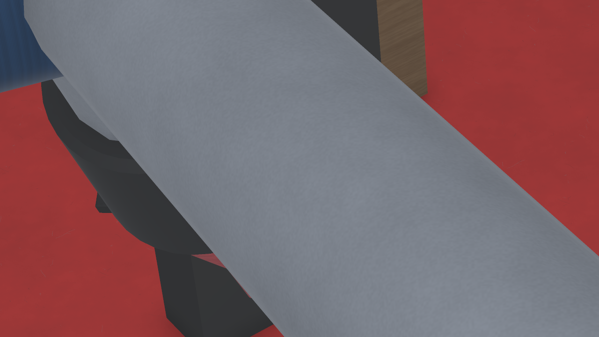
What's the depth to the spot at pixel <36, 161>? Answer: Depth: 238.4 centimeters.
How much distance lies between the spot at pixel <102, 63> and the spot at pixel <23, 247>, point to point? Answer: Roughly 182.7 centimeters.
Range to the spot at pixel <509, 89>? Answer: 241.2 centimeters or so.
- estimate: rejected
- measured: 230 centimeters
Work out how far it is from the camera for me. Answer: No need to estimate: it's 230 centimeters.
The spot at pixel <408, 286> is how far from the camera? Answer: 35.1 centimeters.
